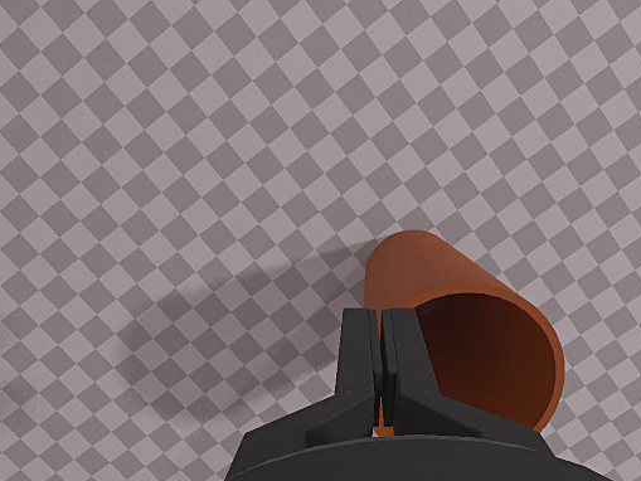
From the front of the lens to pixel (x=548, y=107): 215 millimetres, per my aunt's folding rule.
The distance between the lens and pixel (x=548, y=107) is 215 millimetres.
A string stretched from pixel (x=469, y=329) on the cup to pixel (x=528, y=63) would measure 97 millimetres.
